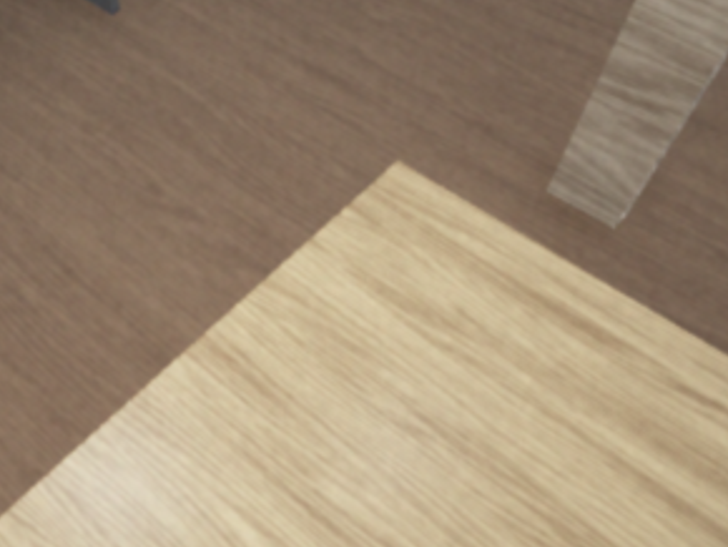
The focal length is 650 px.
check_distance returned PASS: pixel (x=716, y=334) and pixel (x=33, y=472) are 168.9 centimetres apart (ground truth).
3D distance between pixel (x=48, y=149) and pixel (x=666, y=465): 189.6 centimetres
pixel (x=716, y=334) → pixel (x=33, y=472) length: 168.9 centimetres
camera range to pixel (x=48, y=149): 198.1 centimetres
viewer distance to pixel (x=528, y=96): 227.9 centimetres
